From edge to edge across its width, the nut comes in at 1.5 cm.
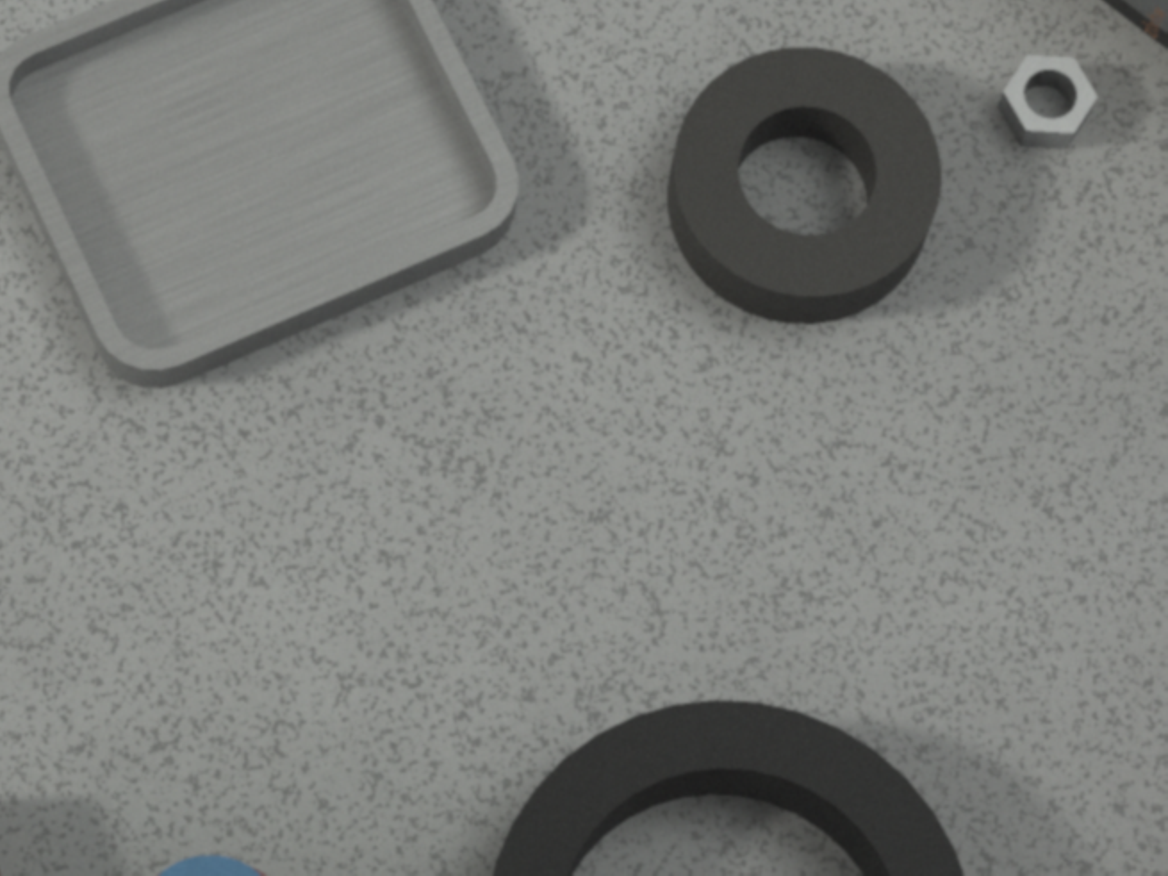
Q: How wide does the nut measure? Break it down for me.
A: Real span: about 1.5 cm, as given
There's nothing to calculate: the width is 1.5 cm.
